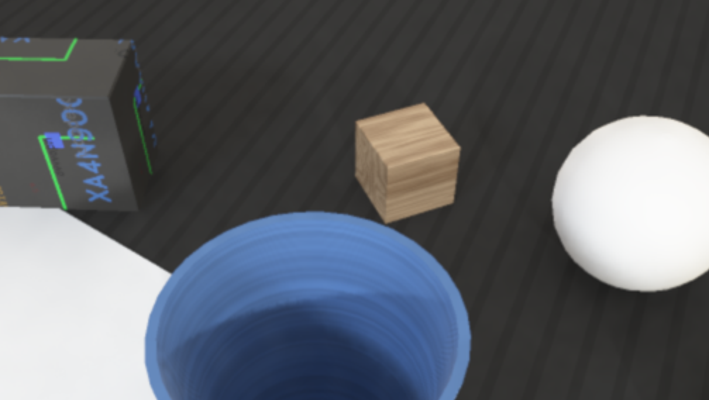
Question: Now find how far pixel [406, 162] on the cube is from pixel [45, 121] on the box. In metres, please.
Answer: A string stretched from pixel [45, 121] on the box to pixel [406, 162] on the cube would measure 0.147 metres.

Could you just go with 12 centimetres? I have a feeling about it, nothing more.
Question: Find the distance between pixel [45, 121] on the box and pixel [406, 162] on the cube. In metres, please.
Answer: In the real scene, pixel [45, 121] on the box and pixel [406, 162] on the cube are separated by 0.147 metres, point to point.

